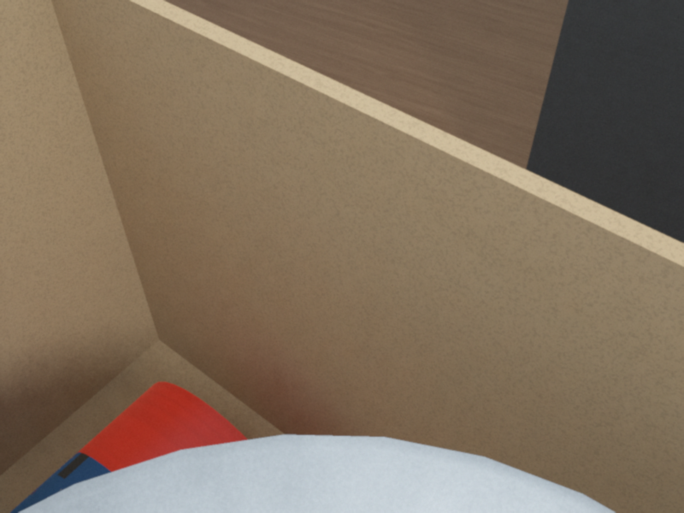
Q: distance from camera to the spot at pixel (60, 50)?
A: approximately 10.4 inches
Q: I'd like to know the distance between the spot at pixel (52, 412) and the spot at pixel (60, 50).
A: approximately 7.2 inches
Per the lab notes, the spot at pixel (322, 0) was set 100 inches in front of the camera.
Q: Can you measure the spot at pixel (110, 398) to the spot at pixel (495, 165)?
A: approximately 11.2 inches
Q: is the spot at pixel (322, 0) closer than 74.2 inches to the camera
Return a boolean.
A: false
